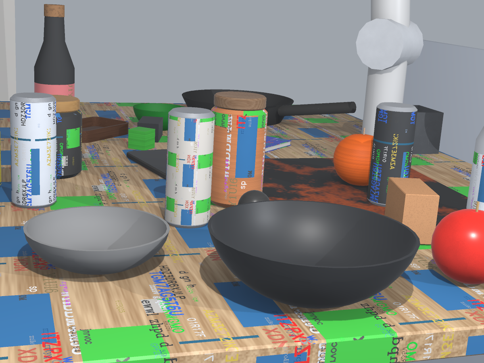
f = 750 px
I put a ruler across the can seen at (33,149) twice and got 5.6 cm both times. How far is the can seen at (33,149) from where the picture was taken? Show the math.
Physical span ~ 5.6 cm, as given
Edge pixels: (10, 150), (55, 150)
Span in pixels = 55 - 10 = 45 px
Depth = focal length * physical span / span in pixels = 750 * 5.6 / 45 = 93.3 cm
